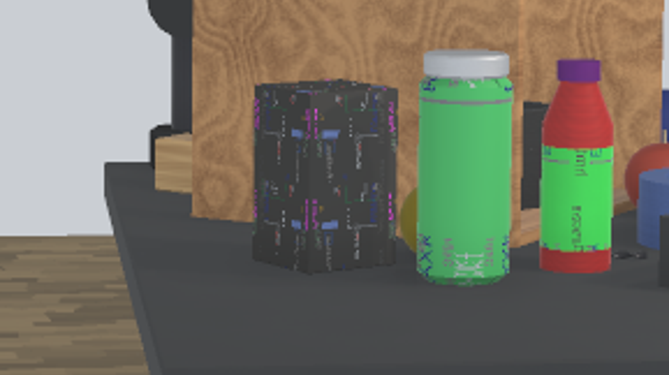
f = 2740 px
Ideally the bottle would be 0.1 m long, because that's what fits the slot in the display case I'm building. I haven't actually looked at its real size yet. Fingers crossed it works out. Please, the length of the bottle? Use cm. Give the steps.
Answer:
Distance from the camera ≈ 185.1 cm
Endpoints: (574, 272), (580, 59)
Size in the image = √((580 - 574)² + (272 - 59)²) = 213 px
Actual size = distance from the camera · size in the image / focal length = 185.1 · 213 / 2740 = 14.4 cm
